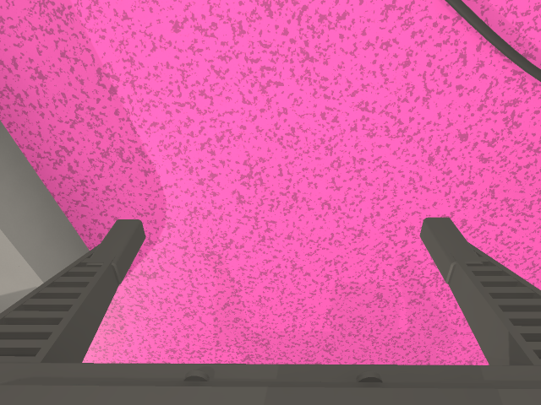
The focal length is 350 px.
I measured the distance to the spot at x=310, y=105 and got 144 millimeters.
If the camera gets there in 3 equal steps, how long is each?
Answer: That would be 48 millimeters.
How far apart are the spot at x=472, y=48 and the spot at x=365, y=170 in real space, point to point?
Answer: Straight line: 60 millimeters.
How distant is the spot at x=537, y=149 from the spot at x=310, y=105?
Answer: Straight line: 100 millimeters.
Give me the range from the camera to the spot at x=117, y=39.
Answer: It's 133 millimeters away.
